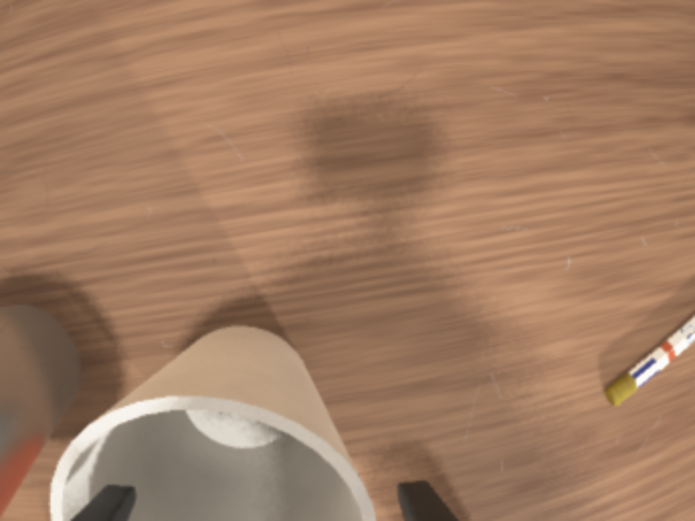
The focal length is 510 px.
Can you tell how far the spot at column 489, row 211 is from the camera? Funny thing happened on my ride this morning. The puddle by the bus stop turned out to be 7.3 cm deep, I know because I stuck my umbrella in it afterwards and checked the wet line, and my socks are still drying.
about 19.9 cm
